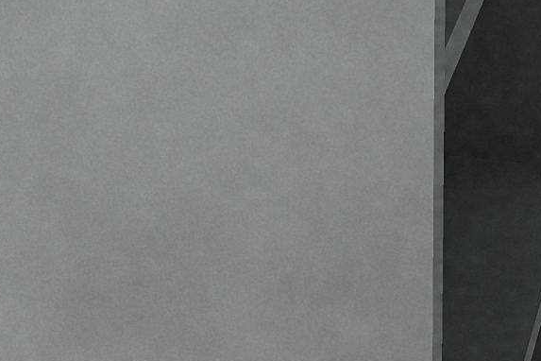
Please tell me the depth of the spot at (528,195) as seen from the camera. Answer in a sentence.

Measured from the camera, the spot at (528,195) is 779 mm away.

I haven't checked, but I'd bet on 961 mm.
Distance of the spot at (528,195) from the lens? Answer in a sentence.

In camera coordinates, the spot at (528,195) has a depth of 779 mm.

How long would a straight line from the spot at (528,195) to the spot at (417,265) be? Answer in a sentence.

The vector from the spot at (528,195) to the spot at (417,265) has a length of 307 mm.

